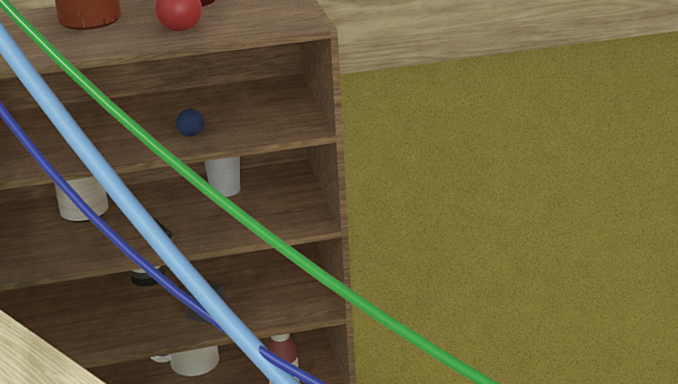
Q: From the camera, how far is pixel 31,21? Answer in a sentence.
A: The camera is separated from pixel 31,21 by 150.9 cm.
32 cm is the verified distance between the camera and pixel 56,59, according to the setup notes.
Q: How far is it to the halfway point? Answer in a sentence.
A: Going by the figure you gave, it's 16 cm.
